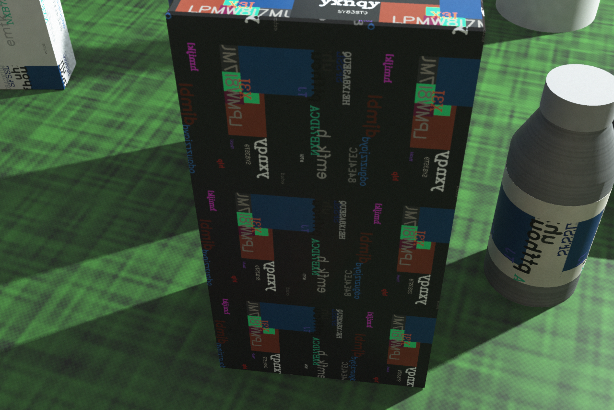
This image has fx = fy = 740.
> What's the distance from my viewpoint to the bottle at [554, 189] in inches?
12.2 inches
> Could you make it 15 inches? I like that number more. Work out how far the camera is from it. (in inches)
12.2 inches
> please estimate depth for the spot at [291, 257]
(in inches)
11 inches
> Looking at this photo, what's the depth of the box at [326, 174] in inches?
9.8 inches
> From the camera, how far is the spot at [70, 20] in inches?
22.5 inches
